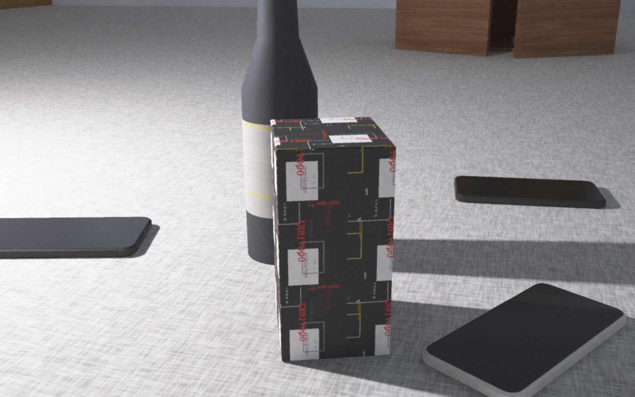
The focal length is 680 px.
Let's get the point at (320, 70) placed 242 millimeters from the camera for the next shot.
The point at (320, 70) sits 1565 millimeters from the camera.
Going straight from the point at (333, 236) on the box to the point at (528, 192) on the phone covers 367 millimeters.
